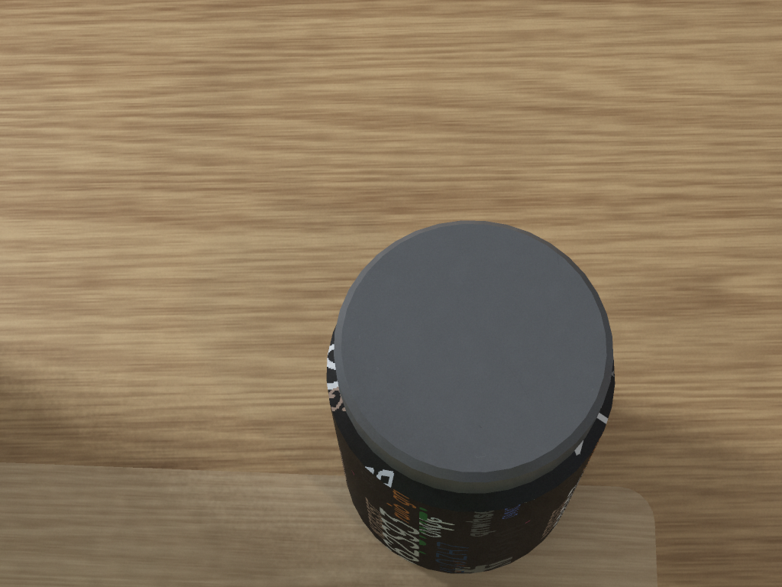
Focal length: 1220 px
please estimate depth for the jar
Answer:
11.8 inches
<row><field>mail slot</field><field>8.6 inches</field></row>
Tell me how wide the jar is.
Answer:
2.9 inches
